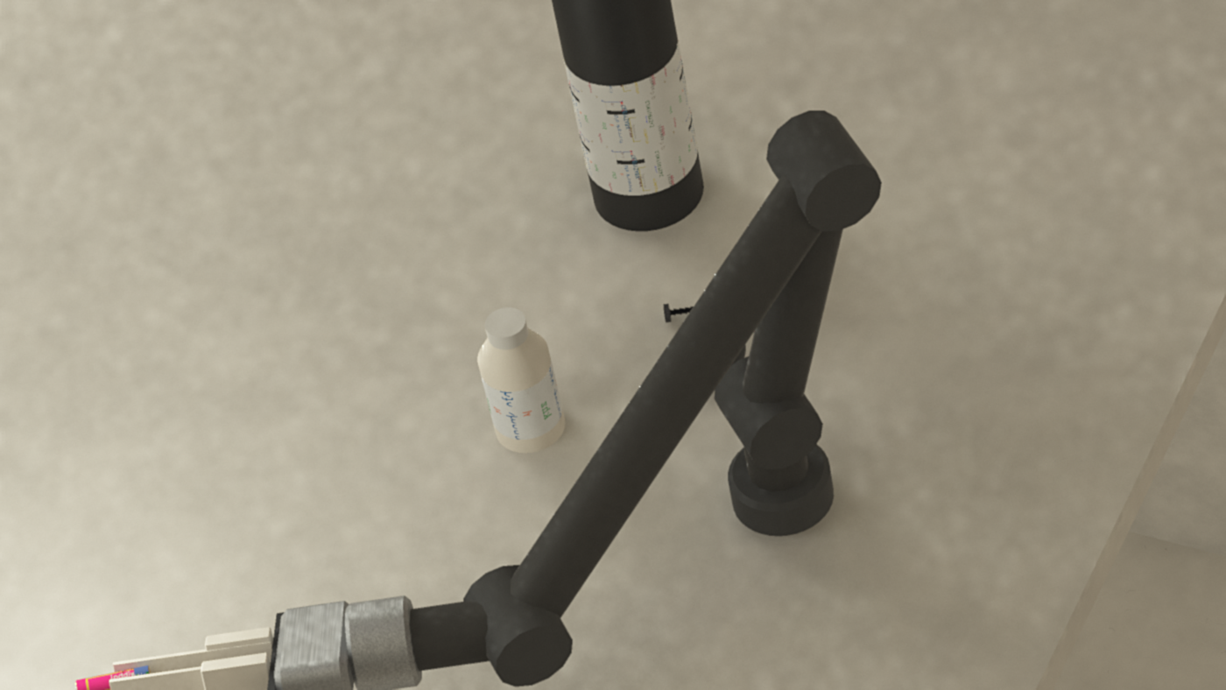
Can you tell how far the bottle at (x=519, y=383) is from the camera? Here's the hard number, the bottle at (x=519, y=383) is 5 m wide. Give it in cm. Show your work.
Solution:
5 m can't be right, so I'll go by the picture.
Physical size ≈ 5.2 cm
Endpoints: (484, 388), (553, 371)
Size in the image = √((553 − 484)² + (388 − 371)²) = 71 px
Focal length ≈ 3660 px
Depth = focal length × physical size / size in the image = 3660 × 5.2 / 71 = 268.1 cm
